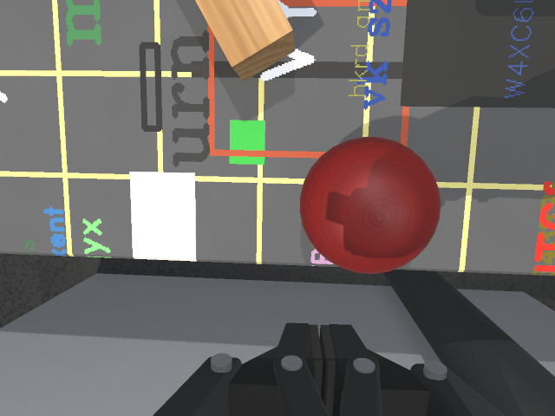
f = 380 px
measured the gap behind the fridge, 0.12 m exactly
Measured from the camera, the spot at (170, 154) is 0.223 m away.
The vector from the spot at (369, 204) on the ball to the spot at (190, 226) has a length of 0.119 m.
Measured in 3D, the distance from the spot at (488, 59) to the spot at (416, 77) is 0.039 m.
